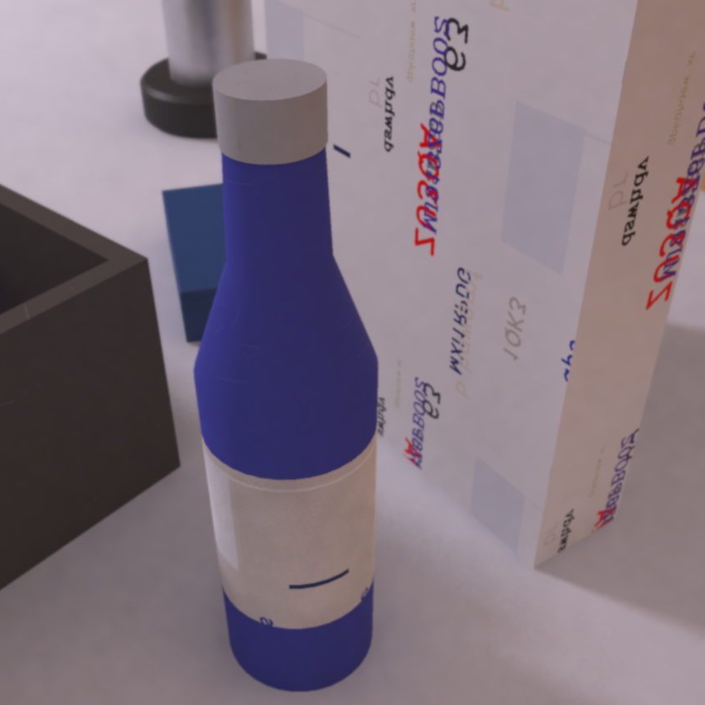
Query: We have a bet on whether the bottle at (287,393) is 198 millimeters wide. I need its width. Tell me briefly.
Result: For the bottle at (287,393), the width is 58 millimeters.
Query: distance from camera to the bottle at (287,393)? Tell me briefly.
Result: The distance from the camera to the bottle at (287,393) is 278 millimeters.
